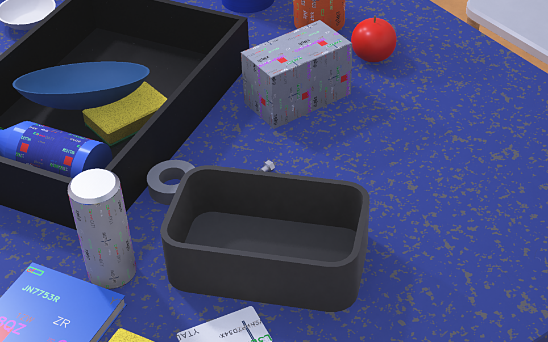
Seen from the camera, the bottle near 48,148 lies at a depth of 44 in.
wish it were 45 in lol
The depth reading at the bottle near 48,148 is 44 in.
